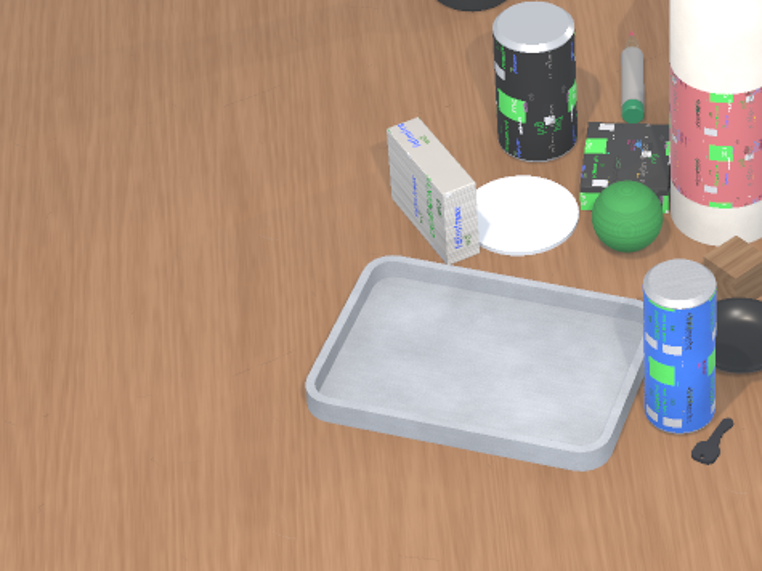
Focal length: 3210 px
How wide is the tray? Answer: approx. 24 centimetres
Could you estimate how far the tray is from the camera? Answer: approx. 245 centimetres
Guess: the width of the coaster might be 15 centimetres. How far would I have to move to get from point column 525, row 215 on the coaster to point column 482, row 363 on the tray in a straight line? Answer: approx. 17 centimetres
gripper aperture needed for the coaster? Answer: approx. 8 centimetres
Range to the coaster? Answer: approx. 258 centimetres
